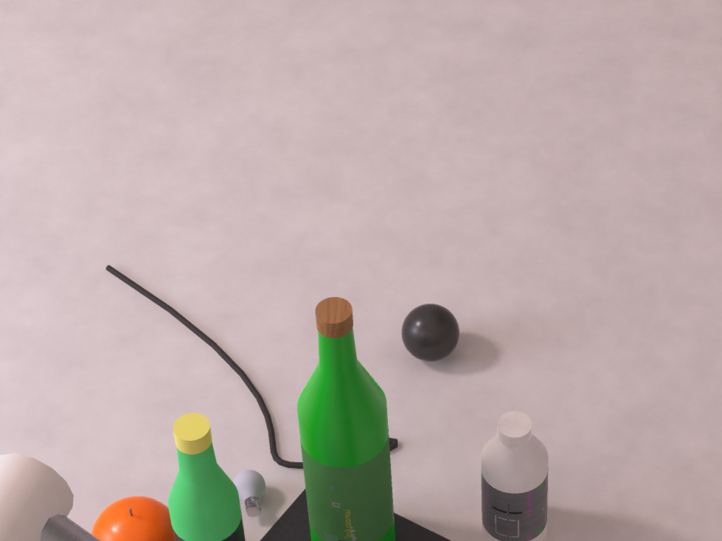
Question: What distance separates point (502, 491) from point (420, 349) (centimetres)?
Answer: 24 centimetres

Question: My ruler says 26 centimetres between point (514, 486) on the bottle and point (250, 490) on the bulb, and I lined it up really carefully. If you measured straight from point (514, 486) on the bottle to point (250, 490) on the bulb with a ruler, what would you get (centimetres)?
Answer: 26 centimetres

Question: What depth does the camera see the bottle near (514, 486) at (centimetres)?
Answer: 182 centimetres

